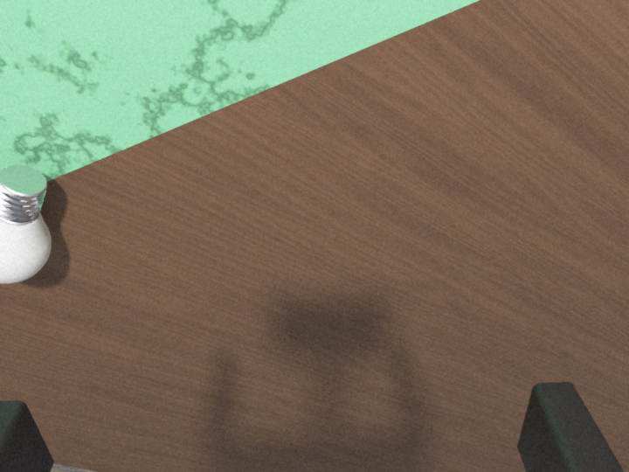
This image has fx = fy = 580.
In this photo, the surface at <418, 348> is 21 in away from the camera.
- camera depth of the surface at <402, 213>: 16.2 in
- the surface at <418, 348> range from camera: 21 in
